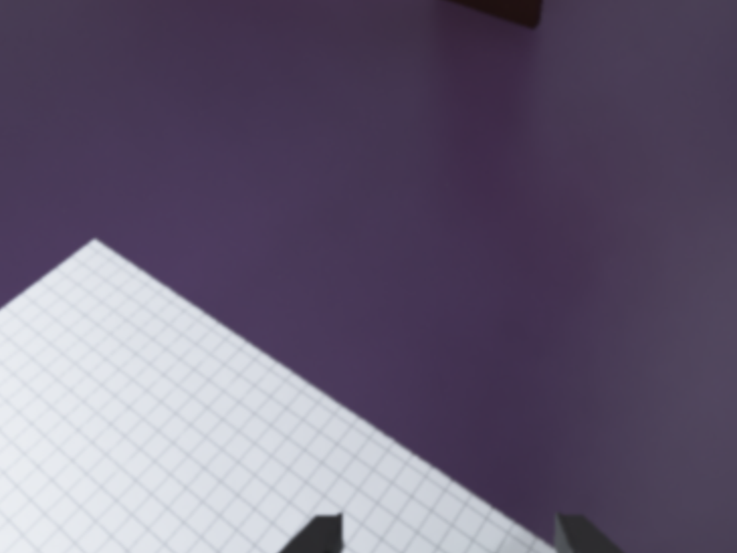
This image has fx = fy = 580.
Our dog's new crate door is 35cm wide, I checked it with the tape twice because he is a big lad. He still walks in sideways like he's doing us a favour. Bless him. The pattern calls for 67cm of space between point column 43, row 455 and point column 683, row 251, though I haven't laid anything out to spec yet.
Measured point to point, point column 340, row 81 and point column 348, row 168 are 42.8cm apart.
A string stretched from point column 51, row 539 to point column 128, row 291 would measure 22.5cm.
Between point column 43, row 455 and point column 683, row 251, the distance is 142.5cm.
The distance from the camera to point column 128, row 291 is 59.2cm.
